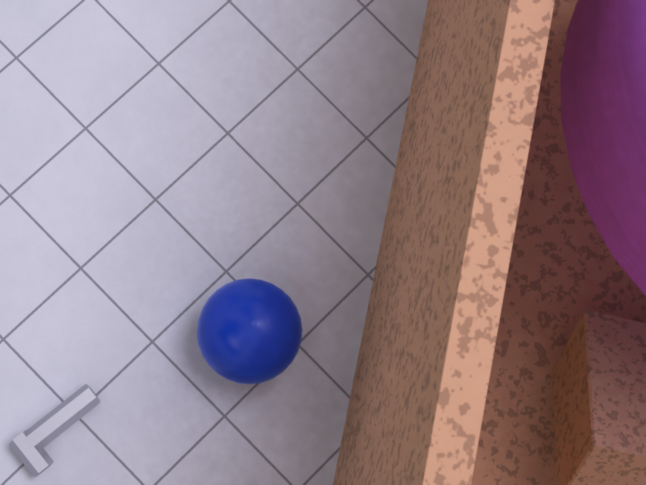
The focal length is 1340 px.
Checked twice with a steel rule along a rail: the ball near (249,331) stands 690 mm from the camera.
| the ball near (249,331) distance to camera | 690 mm |
